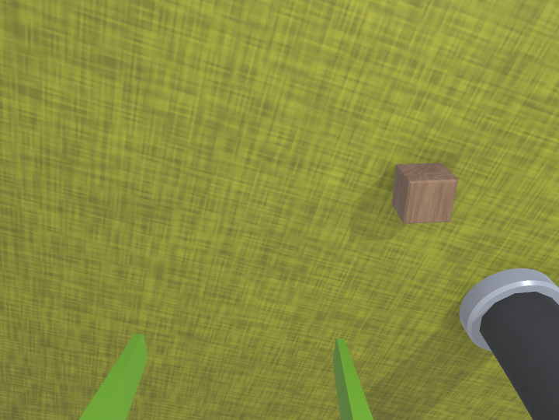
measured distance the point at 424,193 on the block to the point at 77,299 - 323 mm.
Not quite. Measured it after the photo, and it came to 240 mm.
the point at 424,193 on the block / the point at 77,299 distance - 240 mm.
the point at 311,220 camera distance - 234 mm.
